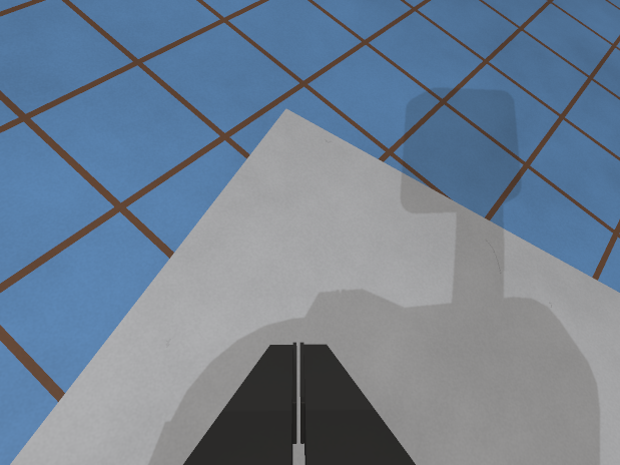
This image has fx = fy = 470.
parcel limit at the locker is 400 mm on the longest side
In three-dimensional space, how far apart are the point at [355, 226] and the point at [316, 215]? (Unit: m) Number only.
0.013

